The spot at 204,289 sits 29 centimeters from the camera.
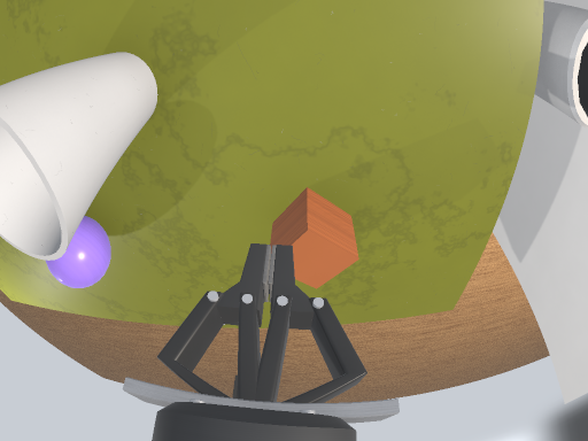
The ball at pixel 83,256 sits 18.4 centimeters from the camera.
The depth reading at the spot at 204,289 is 29 centimeters.
